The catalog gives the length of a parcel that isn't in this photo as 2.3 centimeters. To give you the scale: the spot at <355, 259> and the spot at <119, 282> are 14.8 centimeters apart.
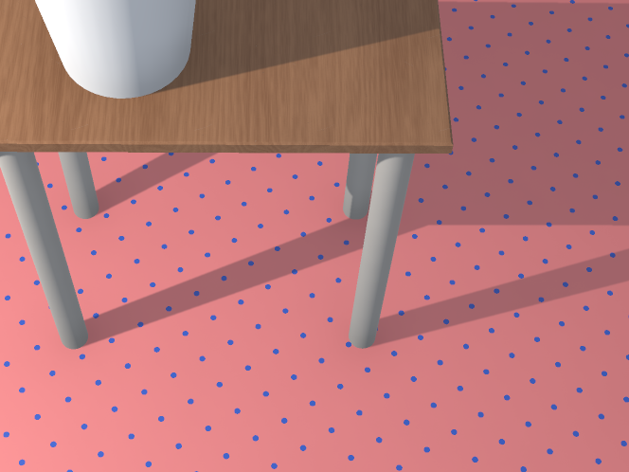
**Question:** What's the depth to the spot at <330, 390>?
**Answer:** Depth: 66 centimeters.

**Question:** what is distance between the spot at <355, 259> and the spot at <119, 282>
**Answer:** It comes to 14.8 centimeters.

